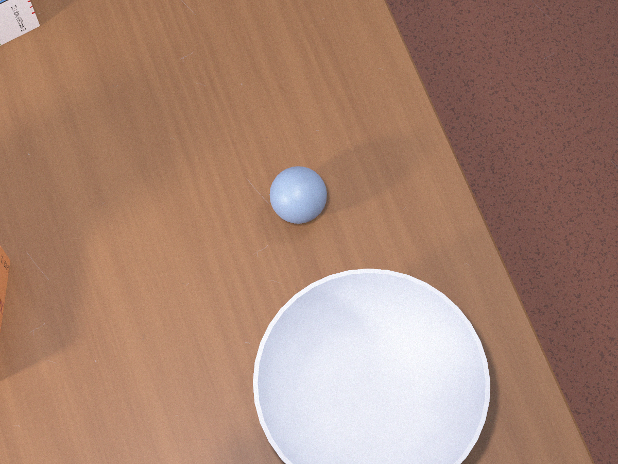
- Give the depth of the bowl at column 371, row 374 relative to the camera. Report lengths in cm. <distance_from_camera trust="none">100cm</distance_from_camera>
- 82.9 centimeters
